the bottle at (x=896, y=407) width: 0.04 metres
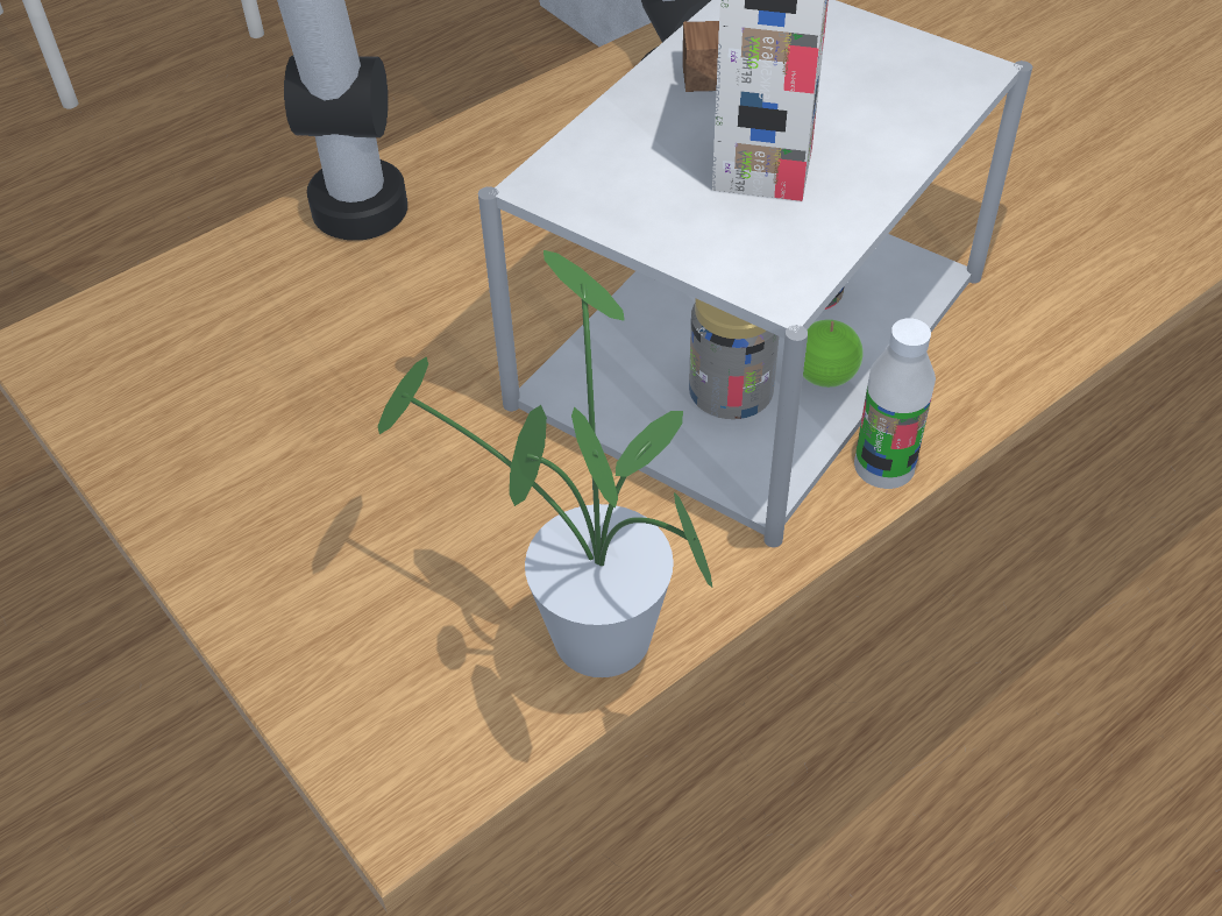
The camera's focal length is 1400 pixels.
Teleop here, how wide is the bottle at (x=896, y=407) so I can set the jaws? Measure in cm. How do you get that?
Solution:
Actual size ≈ 4.0 cm (as stated)
Answer: 4.0 cm
